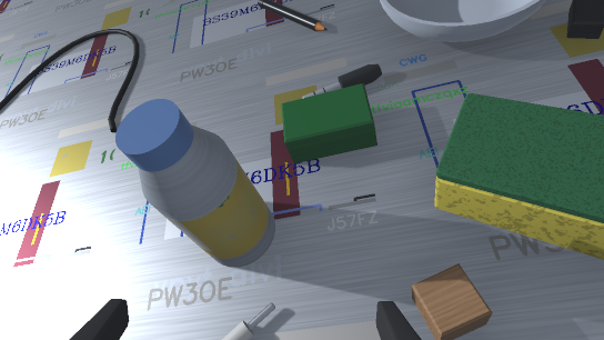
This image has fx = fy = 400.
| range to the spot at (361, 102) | 9.9in. |
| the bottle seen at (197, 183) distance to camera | 6.9in. |
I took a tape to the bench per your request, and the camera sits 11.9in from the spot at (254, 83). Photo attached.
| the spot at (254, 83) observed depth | 11.9in. |
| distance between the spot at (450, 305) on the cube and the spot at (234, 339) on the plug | 4in. |
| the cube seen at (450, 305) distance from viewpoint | 6.5in. |
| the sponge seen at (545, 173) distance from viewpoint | 6.7in. |
